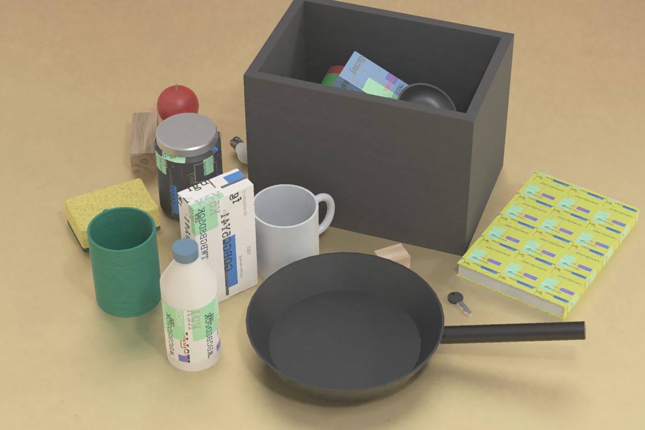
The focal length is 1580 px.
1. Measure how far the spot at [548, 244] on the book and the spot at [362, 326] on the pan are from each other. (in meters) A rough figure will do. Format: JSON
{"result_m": 0.3}
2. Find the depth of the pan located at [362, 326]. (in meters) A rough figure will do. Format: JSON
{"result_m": 2}
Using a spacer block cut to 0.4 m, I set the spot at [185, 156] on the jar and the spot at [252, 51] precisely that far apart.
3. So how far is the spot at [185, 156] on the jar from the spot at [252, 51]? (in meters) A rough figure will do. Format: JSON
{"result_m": 0.4}
